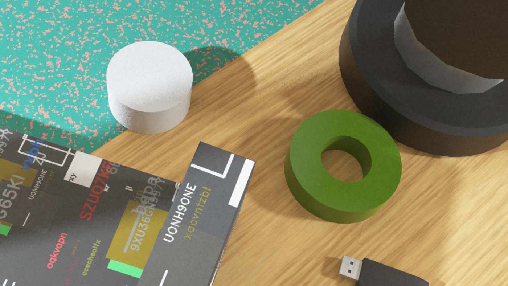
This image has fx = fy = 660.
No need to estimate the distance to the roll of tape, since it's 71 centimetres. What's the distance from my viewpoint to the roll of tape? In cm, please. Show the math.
Distance = 71.0 cm, as given
There's nothing to calculate: the depth is 71.0 cm.
